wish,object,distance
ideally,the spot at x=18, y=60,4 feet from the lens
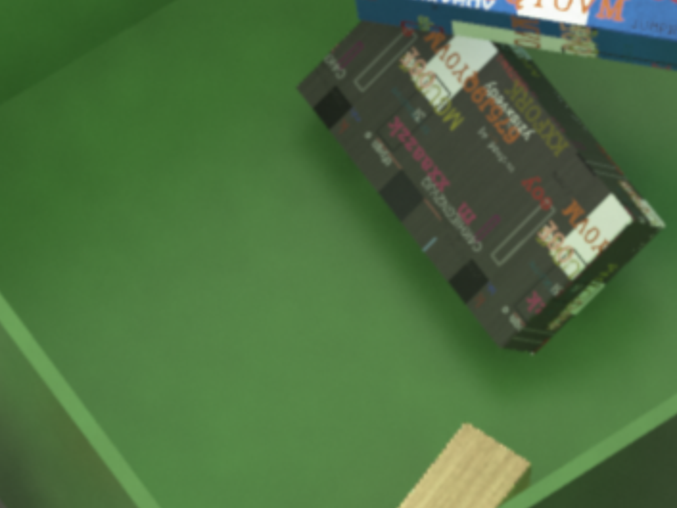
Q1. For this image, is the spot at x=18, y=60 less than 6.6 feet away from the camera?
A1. No.

